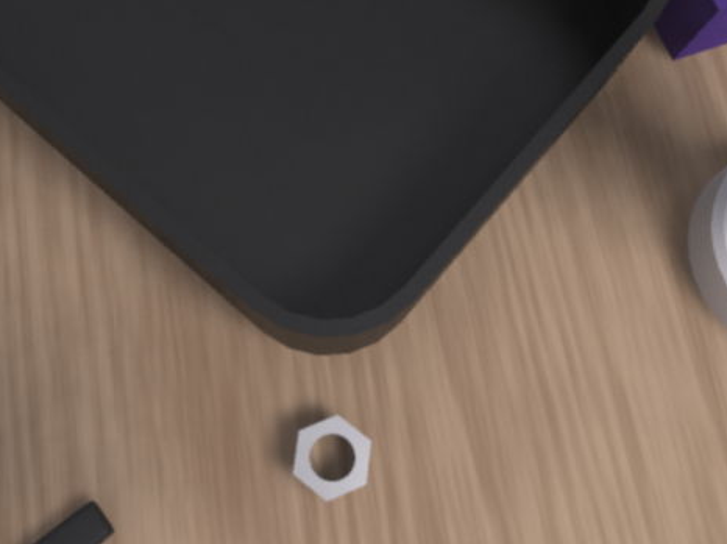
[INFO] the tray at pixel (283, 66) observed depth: 290 millimetres
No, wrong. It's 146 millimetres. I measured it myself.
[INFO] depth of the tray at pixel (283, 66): 146 millimetres
